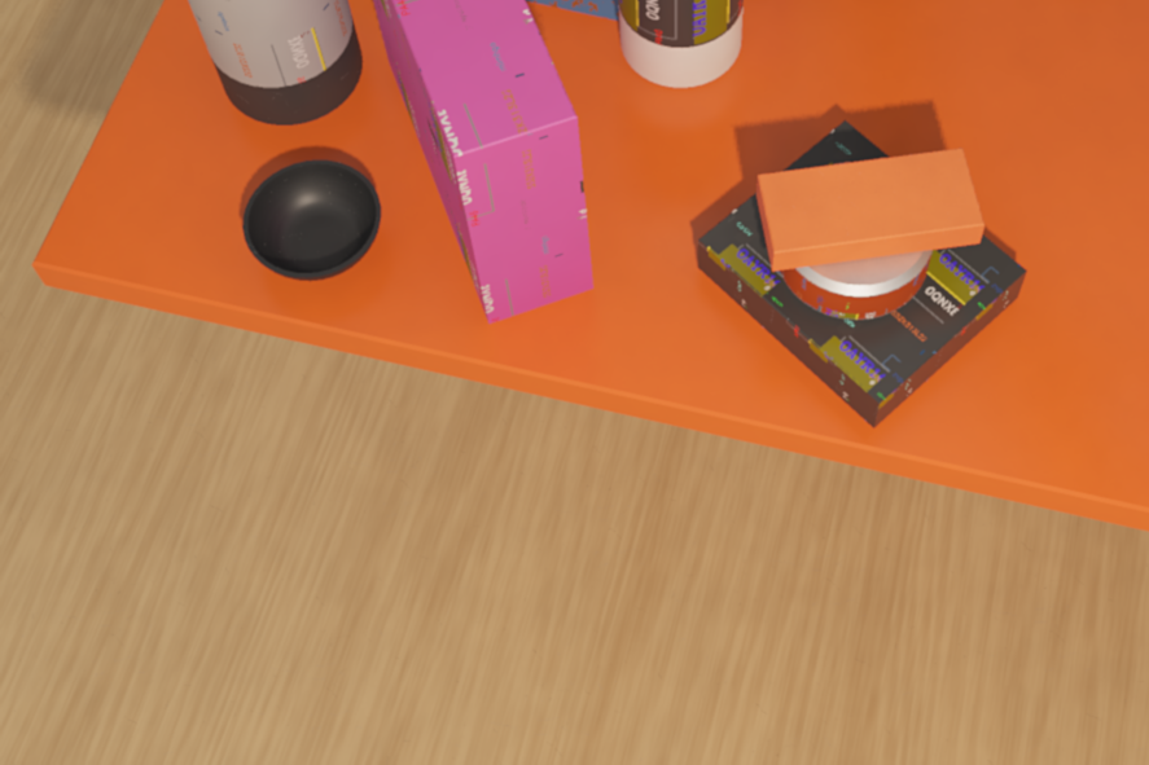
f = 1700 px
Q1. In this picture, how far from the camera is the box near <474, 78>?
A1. Approximately 84 centimetres

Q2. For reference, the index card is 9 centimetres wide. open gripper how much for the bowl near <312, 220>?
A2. Approximately 8 centimetres

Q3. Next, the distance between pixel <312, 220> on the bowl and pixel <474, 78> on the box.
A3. Approximately 21 centimetres

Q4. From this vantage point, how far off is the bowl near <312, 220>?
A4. Approximately 100 centimetres

